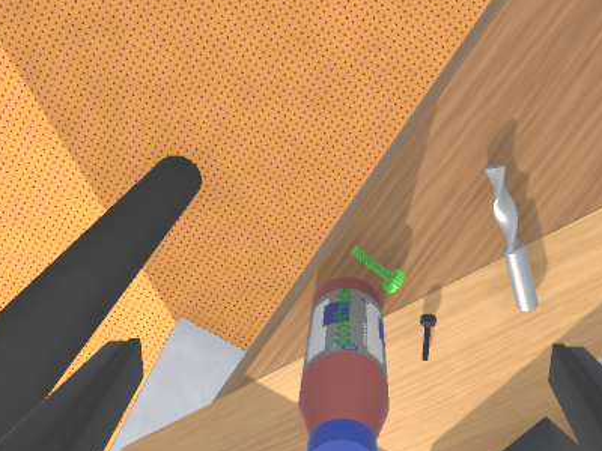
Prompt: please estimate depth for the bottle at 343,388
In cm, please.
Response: Approx. 28.5 cm

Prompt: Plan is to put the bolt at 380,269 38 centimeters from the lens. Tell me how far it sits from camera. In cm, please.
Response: Approx. 36.6 cm

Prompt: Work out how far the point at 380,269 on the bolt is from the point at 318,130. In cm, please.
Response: Approx. 81.7 cm

